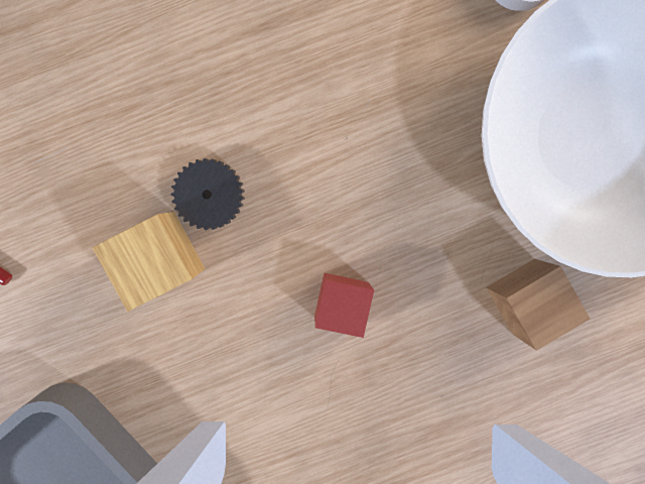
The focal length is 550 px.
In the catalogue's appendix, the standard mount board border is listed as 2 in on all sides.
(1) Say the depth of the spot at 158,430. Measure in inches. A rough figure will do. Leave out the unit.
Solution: 16
